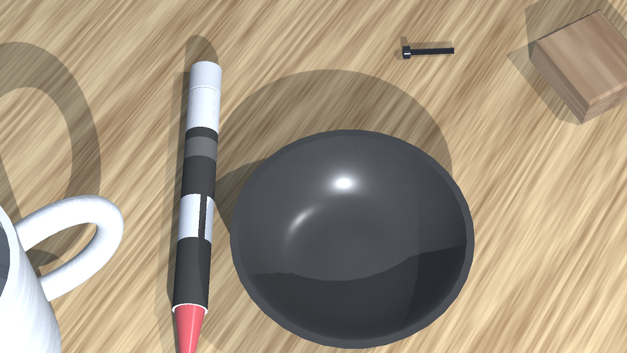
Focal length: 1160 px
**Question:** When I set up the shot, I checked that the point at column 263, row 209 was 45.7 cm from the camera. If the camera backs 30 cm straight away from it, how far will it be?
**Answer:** Going by the figure you gave, it's 75.7 cm.

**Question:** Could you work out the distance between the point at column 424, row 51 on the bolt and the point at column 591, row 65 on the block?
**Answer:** I get 7.2 cm.

